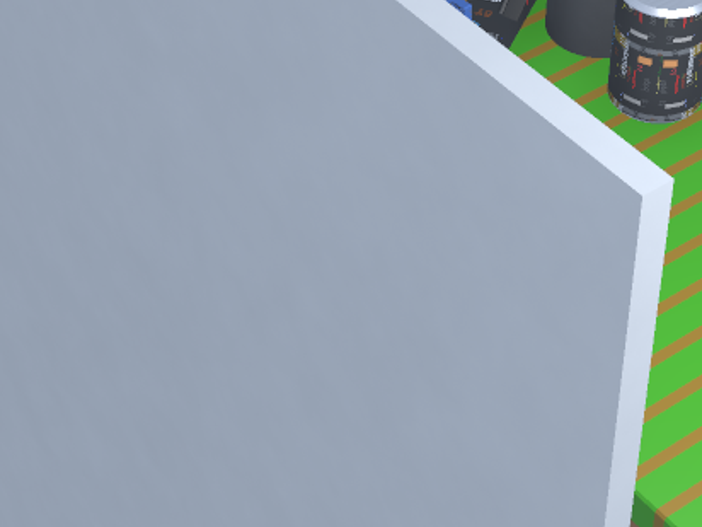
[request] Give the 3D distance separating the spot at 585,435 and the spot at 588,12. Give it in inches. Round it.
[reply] 25 inches
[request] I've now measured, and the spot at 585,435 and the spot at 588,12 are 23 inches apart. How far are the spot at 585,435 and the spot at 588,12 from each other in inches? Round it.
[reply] 23 inches
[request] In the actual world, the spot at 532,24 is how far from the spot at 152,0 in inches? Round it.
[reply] 18 inches
